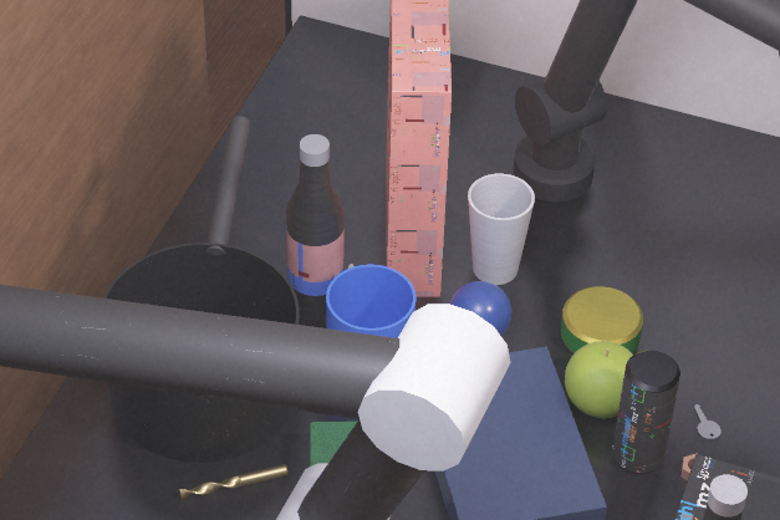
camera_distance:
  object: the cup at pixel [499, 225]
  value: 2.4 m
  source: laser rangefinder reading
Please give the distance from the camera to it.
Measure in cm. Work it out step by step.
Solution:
Depth = 240.0 cm (given)
No estimate is needed, so the answer is 240.0 cm.
